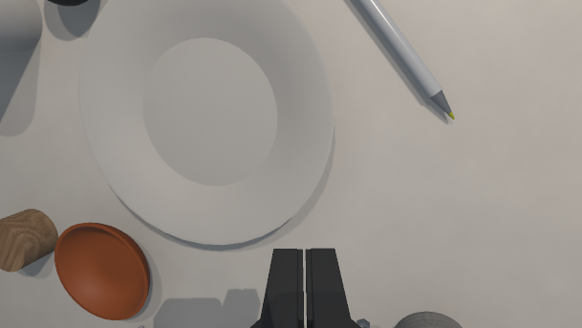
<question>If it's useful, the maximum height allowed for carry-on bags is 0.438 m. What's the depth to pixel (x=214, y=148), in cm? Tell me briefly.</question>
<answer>Looks like 23.1 cm.</answer>
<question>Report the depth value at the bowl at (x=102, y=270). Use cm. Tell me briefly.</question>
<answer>The bowl at (x=102, y=270) sits about 28.6 cm away.</answer>
